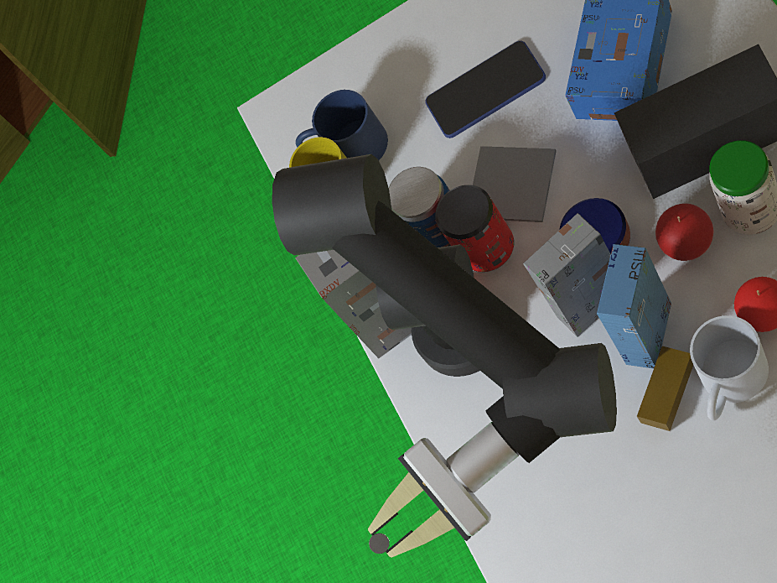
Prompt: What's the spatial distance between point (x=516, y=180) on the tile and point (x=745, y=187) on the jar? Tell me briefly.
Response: Just about 0.34m.

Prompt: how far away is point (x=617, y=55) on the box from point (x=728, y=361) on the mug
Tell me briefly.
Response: Approximately 0.43m.

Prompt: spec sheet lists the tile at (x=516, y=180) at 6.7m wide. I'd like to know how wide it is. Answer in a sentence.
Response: Roughly 0.1m. The 6.7m figure must have the wrong number or unit.

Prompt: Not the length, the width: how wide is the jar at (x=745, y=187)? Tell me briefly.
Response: Probably around 0.07m.

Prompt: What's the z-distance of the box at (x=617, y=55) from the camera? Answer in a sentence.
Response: The box at (x=617, y=55) sits about 2.16m away.

